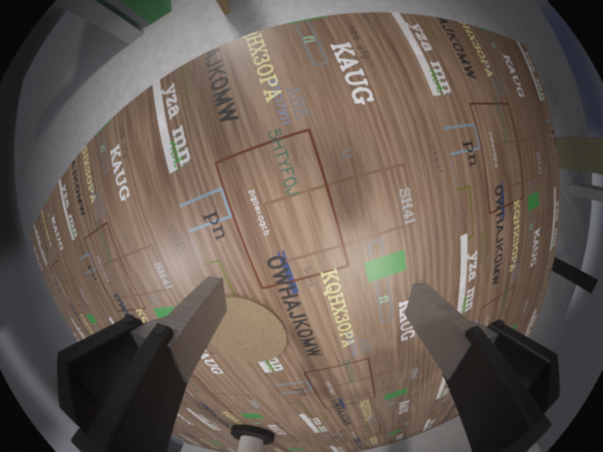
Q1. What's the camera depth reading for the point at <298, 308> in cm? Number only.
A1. 18.1

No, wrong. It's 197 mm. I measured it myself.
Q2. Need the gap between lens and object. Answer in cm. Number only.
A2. 19.7

